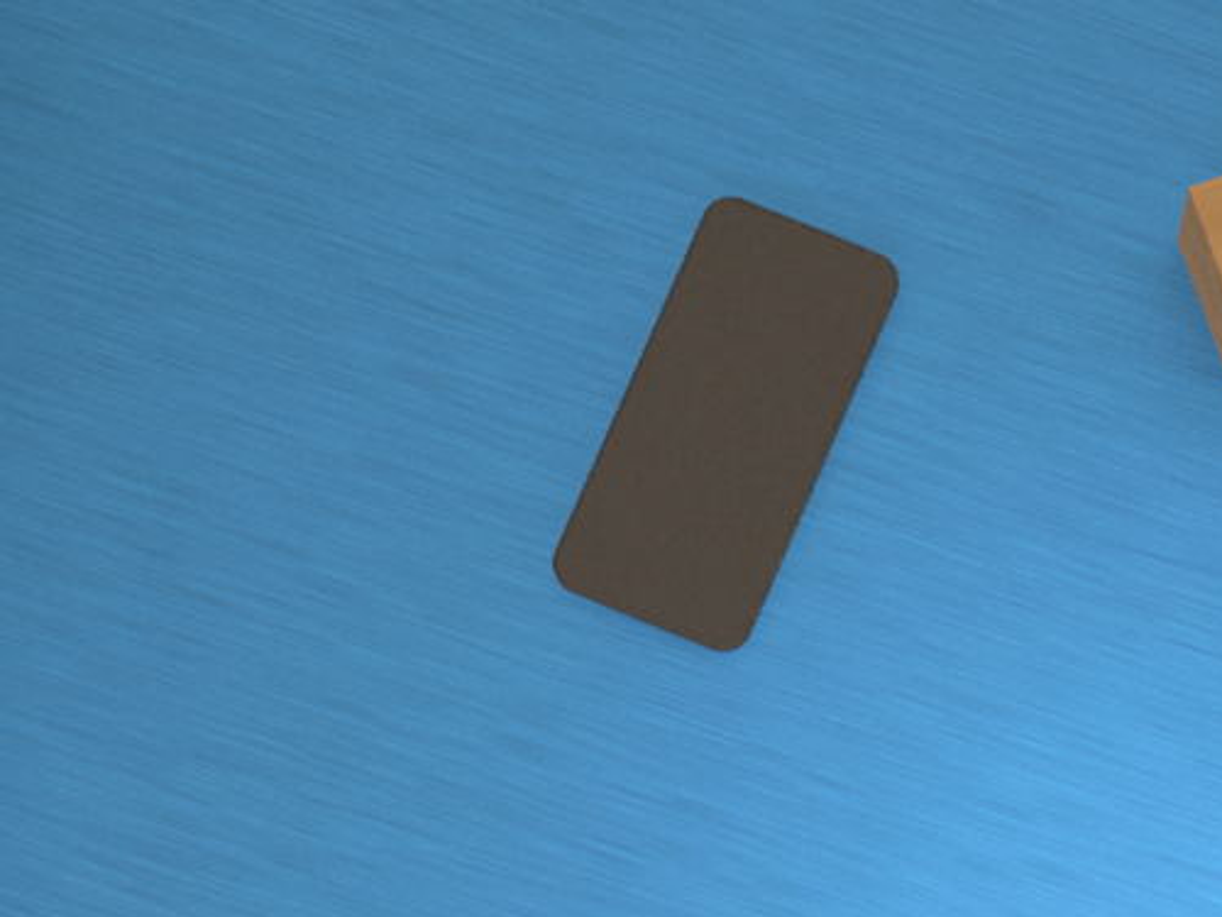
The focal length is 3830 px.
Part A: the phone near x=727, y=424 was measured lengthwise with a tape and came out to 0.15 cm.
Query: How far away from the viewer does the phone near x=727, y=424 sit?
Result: Roughly 1.27 m from the viewpoint.
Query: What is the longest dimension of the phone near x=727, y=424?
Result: Roughly 0.15 m. The 0.15 cm figure must have the wrong number or unit.
